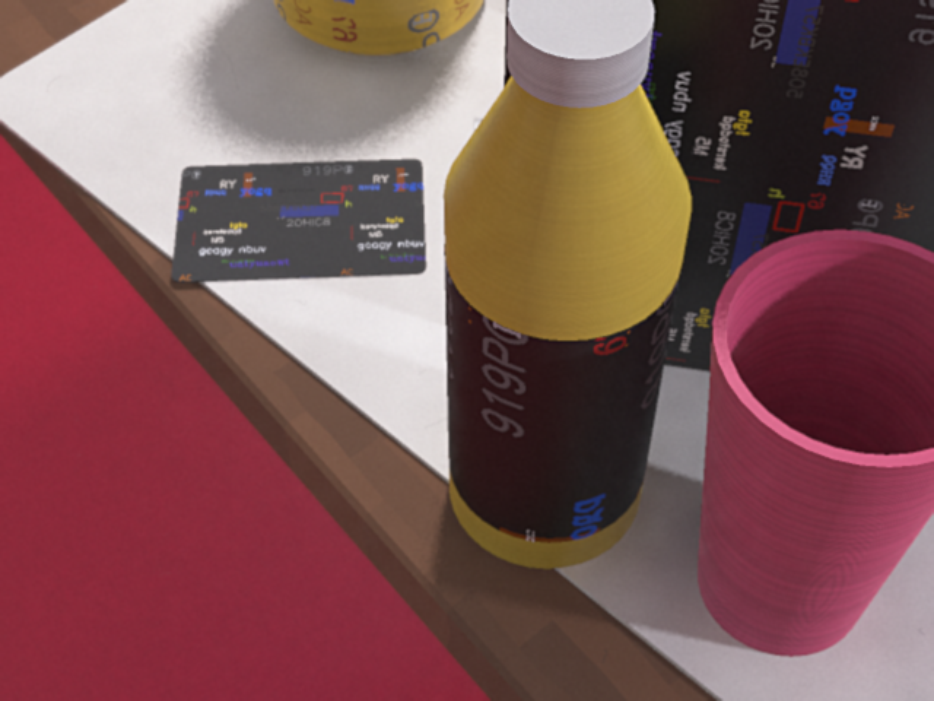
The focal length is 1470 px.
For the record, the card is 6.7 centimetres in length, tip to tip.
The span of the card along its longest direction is 6.7 centimetres.
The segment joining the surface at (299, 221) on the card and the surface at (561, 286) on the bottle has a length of 15.8 centimetres.
